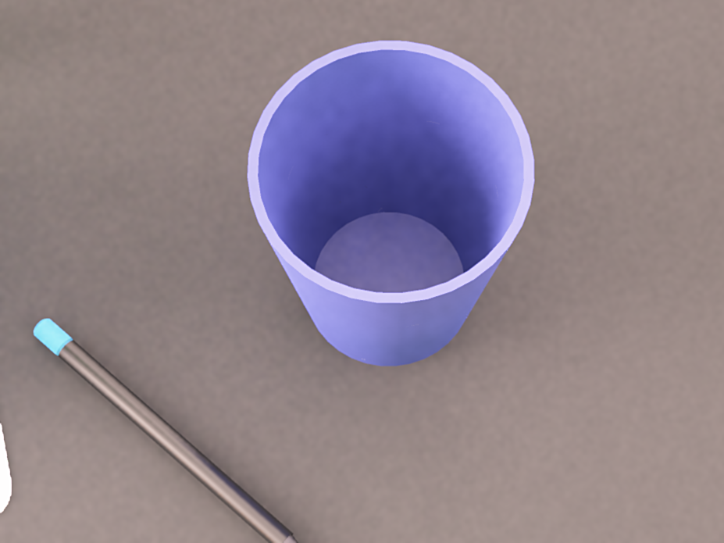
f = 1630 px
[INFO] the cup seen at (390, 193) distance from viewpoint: 571 millimeters
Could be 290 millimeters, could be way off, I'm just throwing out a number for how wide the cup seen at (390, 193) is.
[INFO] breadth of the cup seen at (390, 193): 84 millimeters
